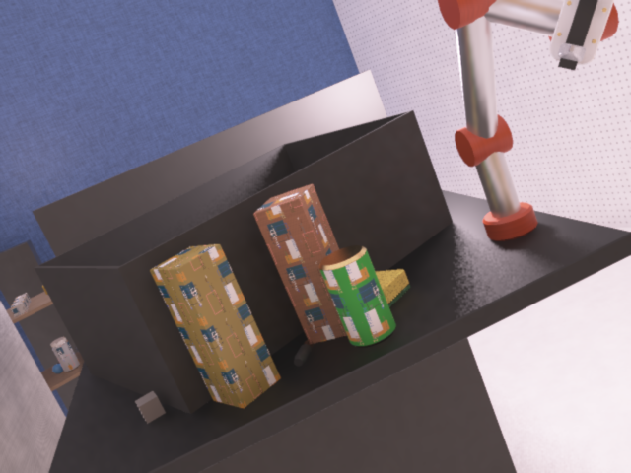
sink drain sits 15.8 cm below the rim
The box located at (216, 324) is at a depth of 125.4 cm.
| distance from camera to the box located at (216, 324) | 125.4 cm |
